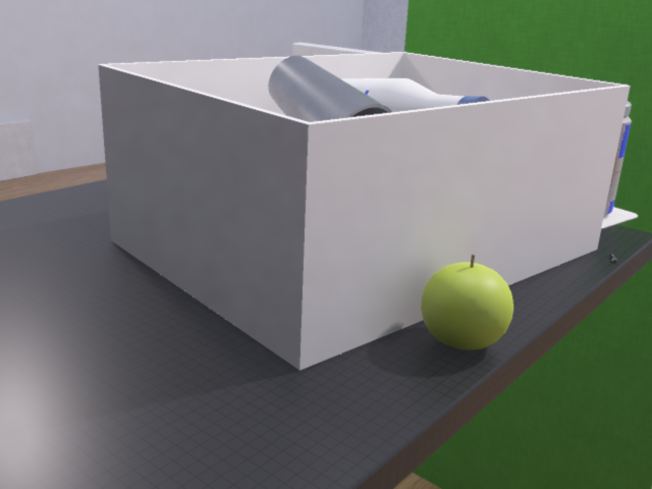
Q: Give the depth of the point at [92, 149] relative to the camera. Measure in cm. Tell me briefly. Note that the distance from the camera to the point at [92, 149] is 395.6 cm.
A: From what you told me, 395.6 cm.
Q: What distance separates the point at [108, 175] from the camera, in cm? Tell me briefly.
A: 65.3 cm.
